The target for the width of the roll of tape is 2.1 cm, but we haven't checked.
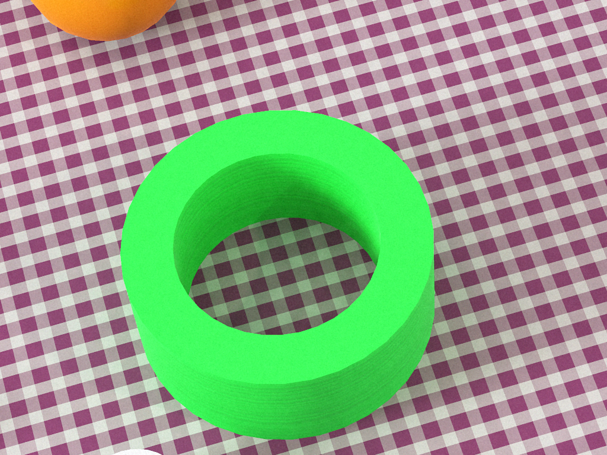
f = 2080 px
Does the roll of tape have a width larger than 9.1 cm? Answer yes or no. yes
